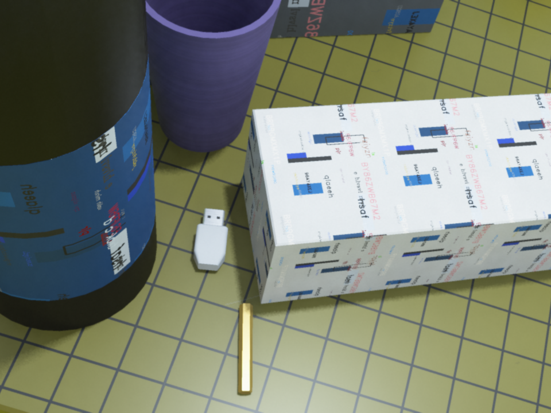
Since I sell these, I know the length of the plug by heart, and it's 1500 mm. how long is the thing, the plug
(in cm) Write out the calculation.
1500 mm can't be right, so I'll go by the picture.
Depth ≈ 41.4 cm
Opposite edges: (207, 270), (214, 209)
Size in the image = √((214 - 207)² + (270 - 209)²) = 61 px
Focal length ≈ 820 px
Physical size = depth · size in the image / focal length = 41.4 · 61 / 820 = 3.1 cm
